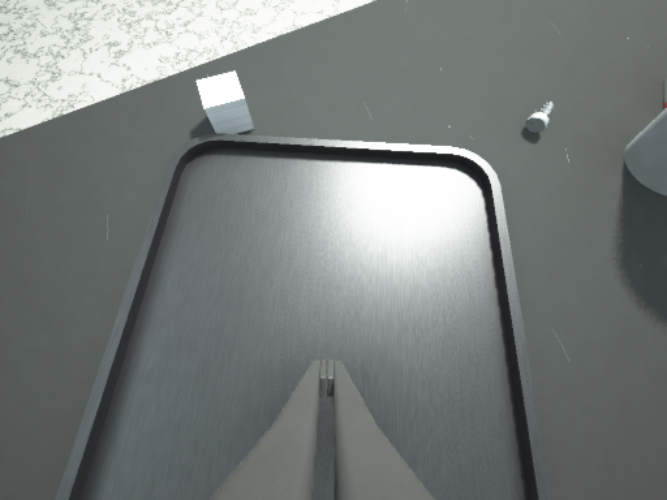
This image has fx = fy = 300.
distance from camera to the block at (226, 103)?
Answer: 0.223m
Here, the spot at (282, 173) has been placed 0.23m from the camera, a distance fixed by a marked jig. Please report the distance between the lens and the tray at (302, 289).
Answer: 0.196m
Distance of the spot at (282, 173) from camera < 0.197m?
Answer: no
